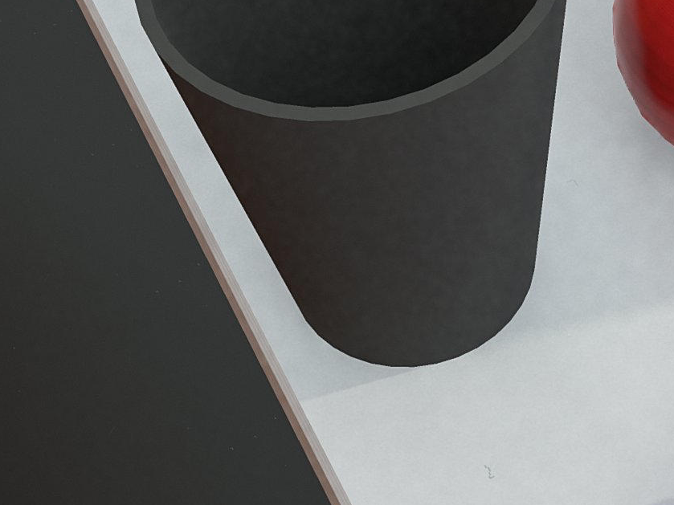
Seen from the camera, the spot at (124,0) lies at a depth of 46 cm.
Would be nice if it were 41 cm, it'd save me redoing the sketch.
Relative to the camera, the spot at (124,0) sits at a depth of 46 cm.
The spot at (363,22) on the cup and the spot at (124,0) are 11 cm apart.
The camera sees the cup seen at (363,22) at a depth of 38 cm.
